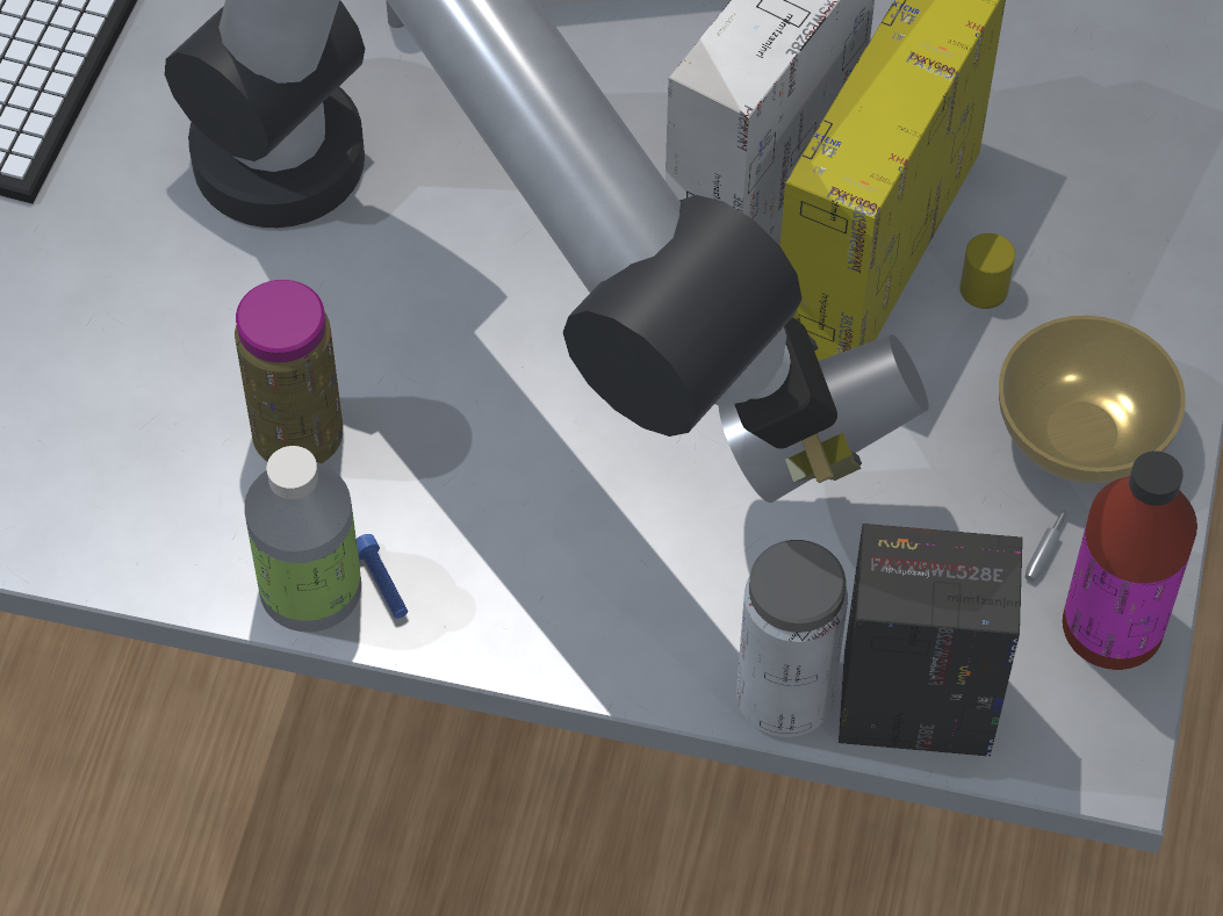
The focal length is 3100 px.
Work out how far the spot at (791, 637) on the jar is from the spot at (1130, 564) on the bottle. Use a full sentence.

The vector from the spot at (791, 637) on the jar to the spot at (1130, 564) on the bottle has a length of 0.21 meters.

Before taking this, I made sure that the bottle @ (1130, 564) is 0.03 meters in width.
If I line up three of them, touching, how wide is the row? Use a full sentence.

That would be 0.09 meters.

